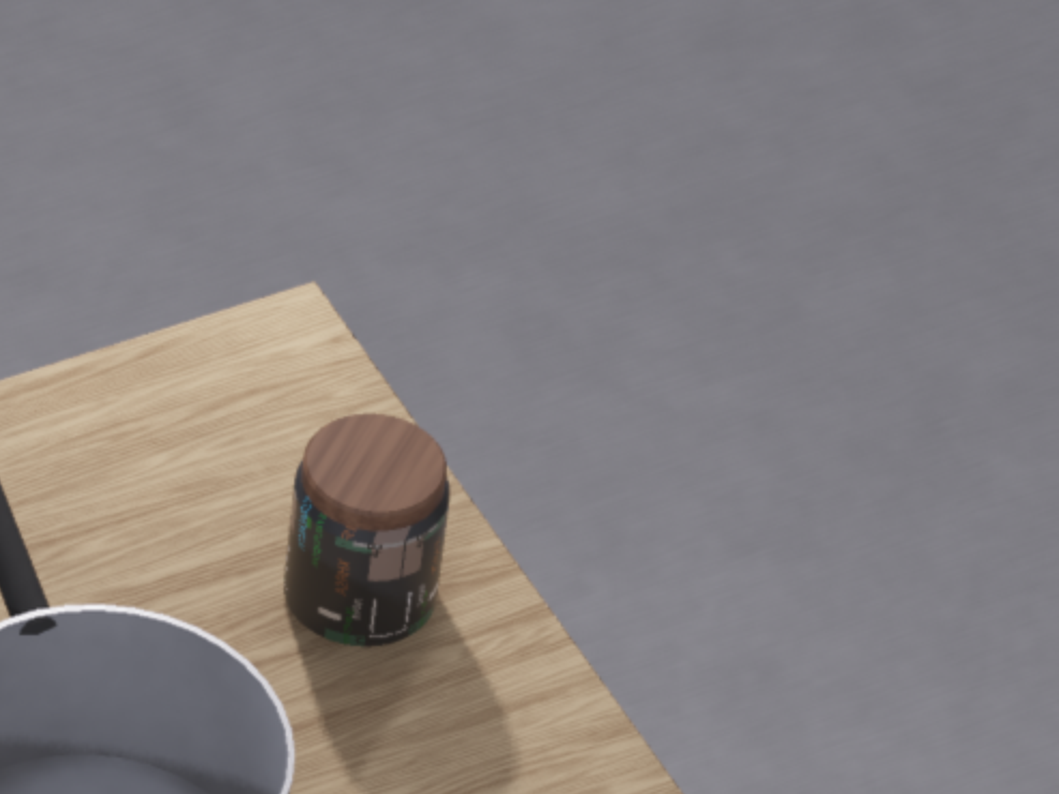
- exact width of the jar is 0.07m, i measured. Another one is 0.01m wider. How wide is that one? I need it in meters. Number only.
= 0.08
